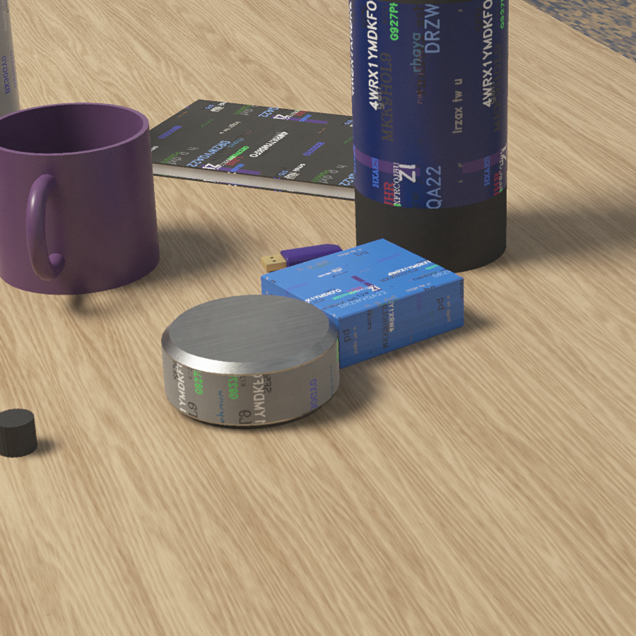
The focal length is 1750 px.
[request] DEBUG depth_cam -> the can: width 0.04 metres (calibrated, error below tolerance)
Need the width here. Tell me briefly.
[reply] The span of the can from edge to edge is 0.04 metres.
